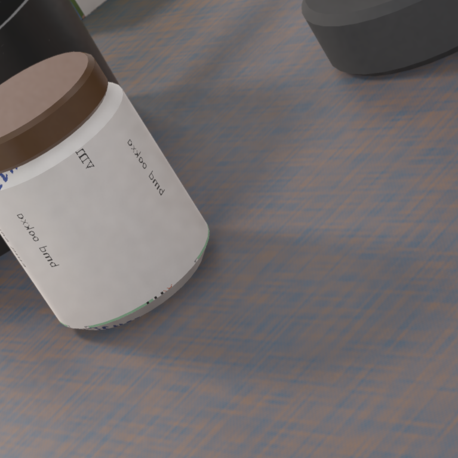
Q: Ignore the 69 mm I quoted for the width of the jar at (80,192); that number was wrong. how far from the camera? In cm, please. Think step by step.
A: Actual size ≈ 7.5 cm
Endpoints: (7, 243), (156, 144)
Size in pixels = √((156 − 7)² + (243 − 144)²) = 179 px
Focal length ≈ 1930 px
Distance = focal length × actual size ÷ size in pixels = 1930 × 7.5 ÷ 179 = 80.9 cm
